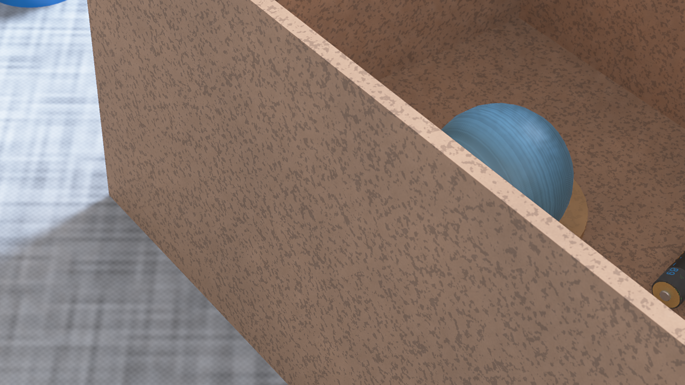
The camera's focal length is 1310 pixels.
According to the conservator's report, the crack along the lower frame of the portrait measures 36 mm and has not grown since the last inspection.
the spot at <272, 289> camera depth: 501 mm.
